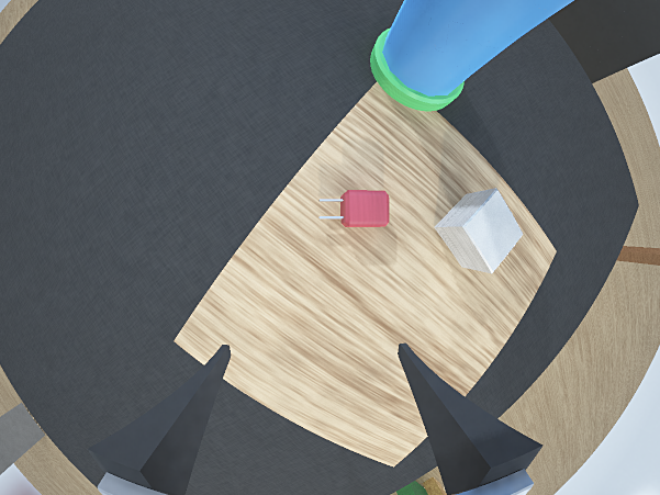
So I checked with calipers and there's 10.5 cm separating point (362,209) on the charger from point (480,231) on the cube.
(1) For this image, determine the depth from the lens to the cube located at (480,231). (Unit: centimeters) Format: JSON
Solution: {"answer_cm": 21.4}
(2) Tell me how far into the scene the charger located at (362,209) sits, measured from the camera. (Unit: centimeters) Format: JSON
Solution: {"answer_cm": 22.5}
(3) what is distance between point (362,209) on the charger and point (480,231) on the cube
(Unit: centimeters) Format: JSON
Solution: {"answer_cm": 10.5}
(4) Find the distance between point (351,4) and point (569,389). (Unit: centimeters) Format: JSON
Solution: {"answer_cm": 311.9}
